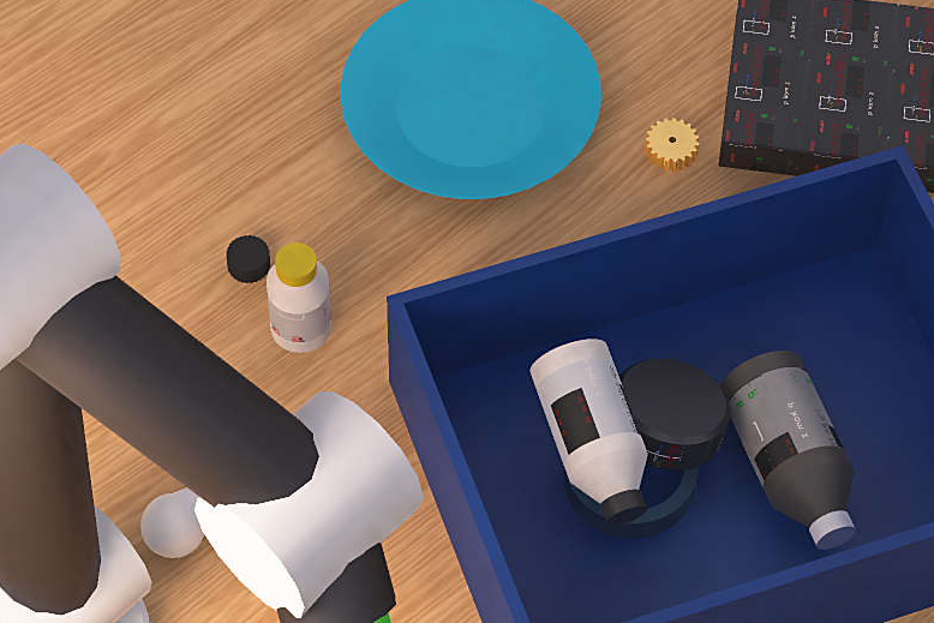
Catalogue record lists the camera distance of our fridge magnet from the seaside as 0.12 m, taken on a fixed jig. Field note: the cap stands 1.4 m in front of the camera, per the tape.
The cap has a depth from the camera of 1.4 m.
